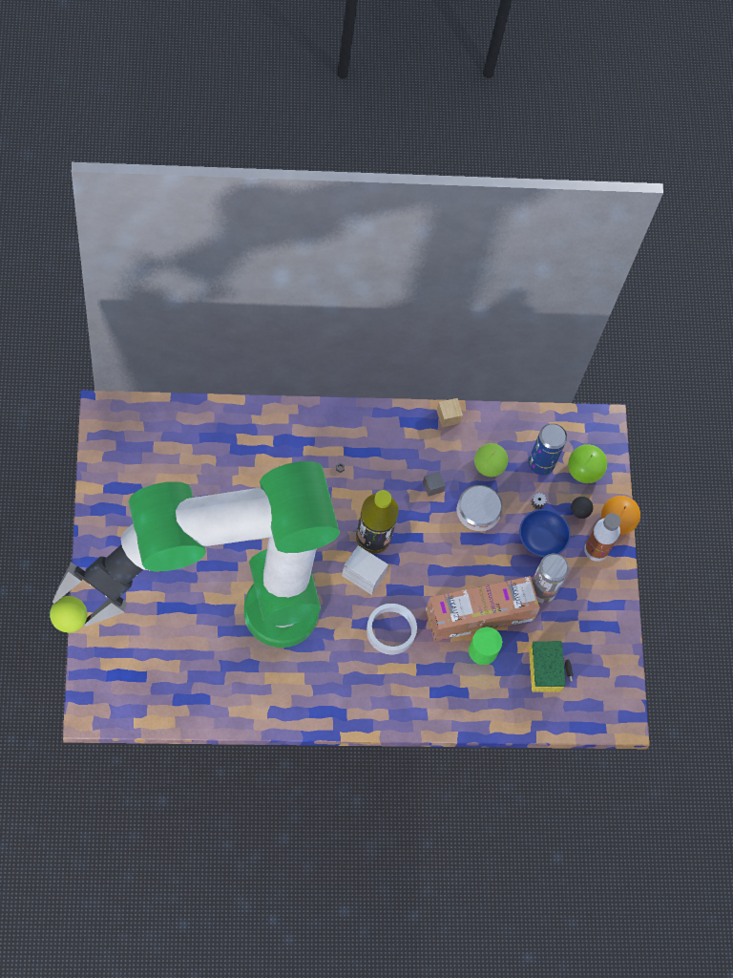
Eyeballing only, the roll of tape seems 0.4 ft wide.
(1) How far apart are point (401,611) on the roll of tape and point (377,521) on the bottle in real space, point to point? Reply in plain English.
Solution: The distance from point (401,611) on the roll of tape to point (377,521) on the bottle is 0.6 ft.
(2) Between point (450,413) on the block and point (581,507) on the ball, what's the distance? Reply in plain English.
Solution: Taking depth into account, point (450,413) on the block and point (581,507) on the ball are 1 ft apart.
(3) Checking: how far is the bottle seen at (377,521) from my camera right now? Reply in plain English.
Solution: Measured from the camera, the bottle seen at (377,521) is 11.3 ft away.
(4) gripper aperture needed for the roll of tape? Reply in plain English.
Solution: For the roll of tape, the width is 0.3 ft.
